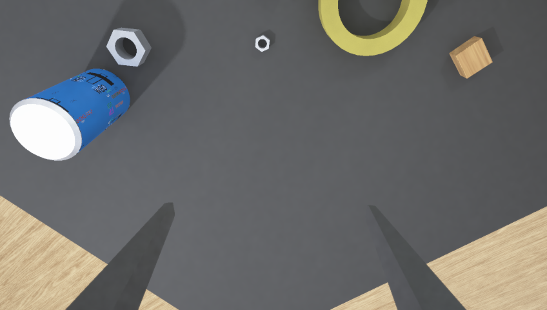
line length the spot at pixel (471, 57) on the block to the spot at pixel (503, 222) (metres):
0.305
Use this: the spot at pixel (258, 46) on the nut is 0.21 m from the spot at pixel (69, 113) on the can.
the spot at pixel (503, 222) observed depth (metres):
0.5
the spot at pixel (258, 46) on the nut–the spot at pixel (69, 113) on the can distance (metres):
0.21
